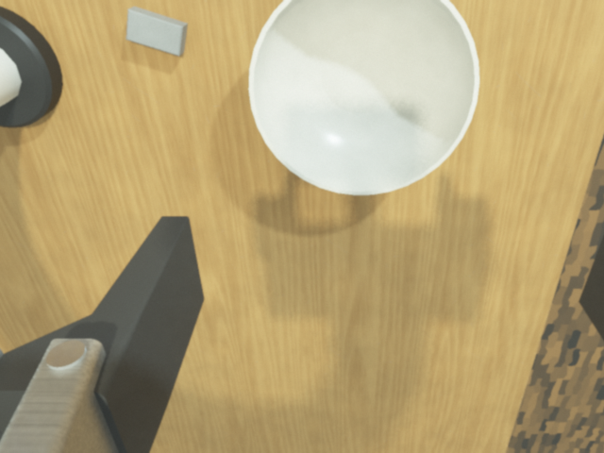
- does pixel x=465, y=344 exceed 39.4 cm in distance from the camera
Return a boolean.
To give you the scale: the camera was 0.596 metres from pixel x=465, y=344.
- true
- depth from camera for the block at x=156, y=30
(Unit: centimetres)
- The camera is 40 cm from the block at x=156, y=30.
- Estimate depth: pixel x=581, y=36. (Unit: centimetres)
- The camera is 38.7 cm from pixel x=581, y=36.
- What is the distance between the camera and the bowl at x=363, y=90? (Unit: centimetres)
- Depth: 42.4 cm.
